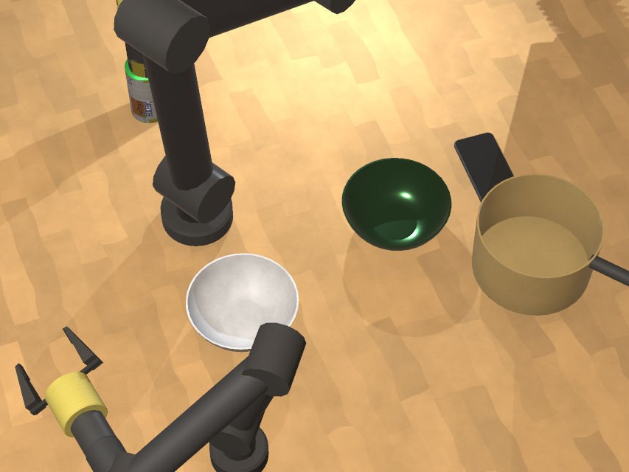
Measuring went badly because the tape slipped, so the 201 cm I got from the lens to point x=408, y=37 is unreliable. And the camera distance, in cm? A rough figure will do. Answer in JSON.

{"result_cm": 264}

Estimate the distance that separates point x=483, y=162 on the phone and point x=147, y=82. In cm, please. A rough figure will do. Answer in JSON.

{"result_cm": 58}

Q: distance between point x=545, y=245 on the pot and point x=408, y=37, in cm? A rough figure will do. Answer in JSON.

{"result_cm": 50}

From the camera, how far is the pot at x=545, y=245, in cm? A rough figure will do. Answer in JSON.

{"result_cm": 238}

